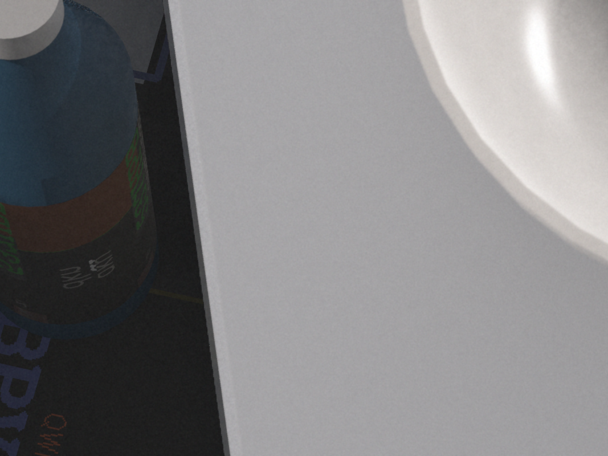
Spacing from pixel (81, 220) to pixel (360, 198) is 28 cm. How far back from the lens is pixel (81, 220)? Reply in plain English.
The depth of pixel (81, 220) is 75.2 cm.
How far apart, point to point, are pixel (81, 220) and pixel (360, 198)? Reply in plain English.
The distance from pixel (81, 220) to pixel (360, 198) is 28 cm.
